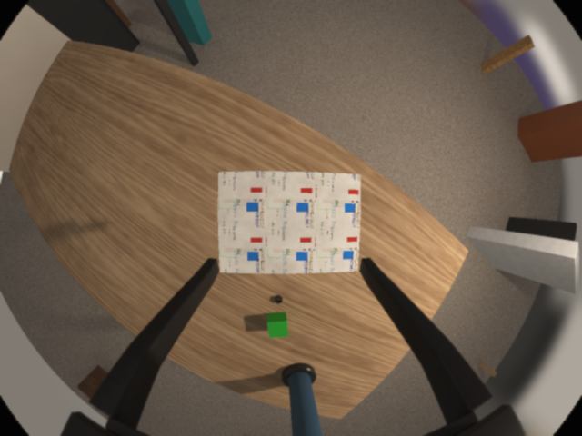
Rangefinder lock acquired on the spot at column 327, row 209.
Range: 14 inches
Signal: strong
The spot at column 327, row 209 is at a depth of 14 inches.
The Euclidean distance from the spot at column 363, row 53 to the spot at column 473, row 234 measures 58.2 inches.
